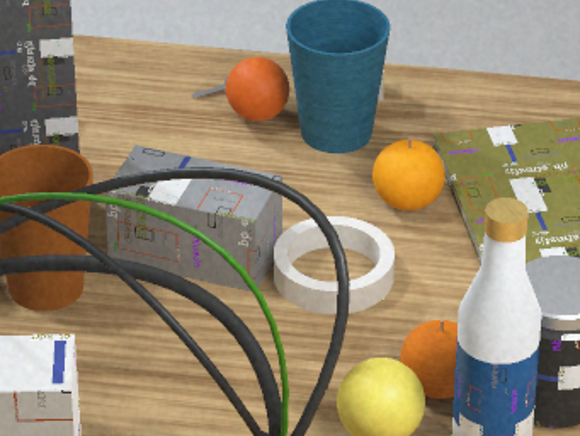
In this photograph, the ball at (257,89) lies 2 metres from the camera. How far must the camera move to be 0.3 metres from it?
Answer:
1.7 metres.
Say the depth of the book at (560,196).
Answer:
1.94 metres.
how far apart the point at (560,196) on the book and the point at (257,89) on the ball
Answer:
0.25 metres.
